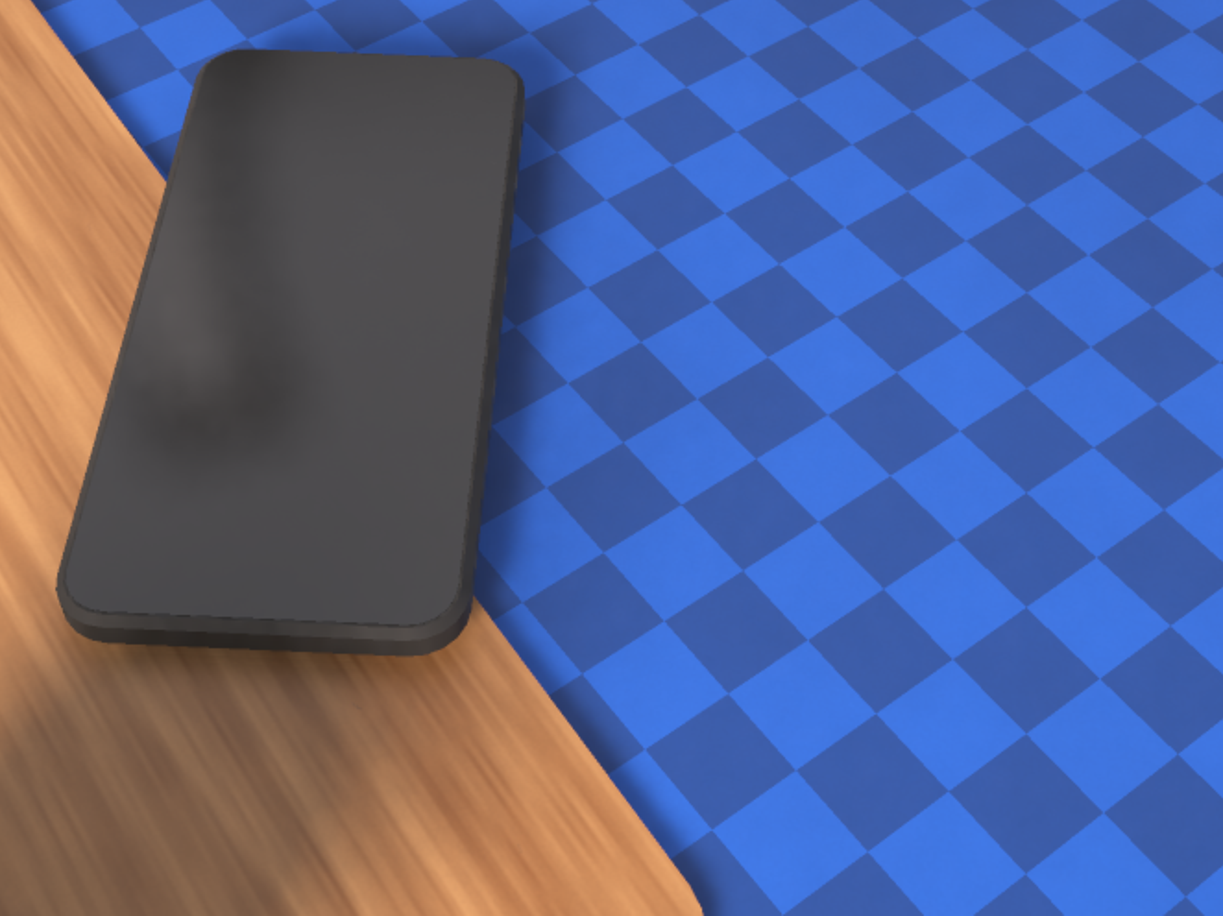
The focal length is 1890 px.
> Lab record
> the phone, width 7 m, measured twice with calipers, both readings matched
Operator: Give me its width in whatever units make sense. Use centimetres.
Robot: About 7 centimetres, going by the photo. Is 7 m a typo?
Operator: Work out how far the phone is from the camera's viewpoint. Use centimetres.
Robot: 34.8 centimetres.
